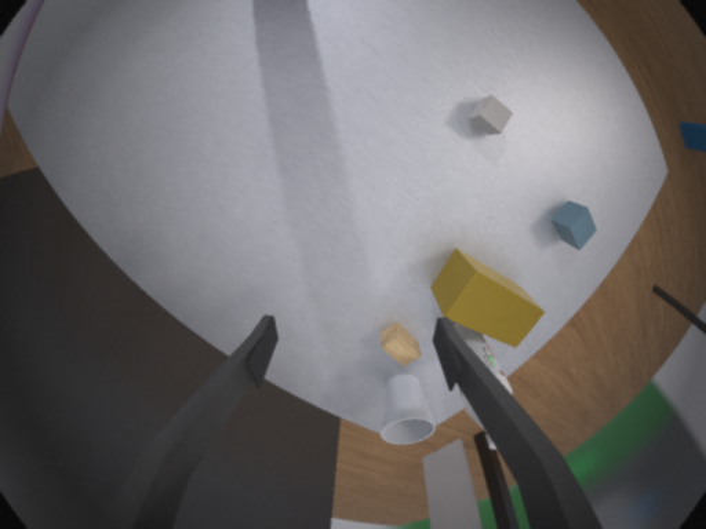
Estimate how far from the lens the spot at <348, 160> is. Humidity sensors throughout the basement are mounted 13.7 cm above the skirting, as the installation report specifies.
approx. 24 cm
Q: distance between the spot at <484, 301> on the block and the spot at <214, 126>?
approx. 33.1 cm
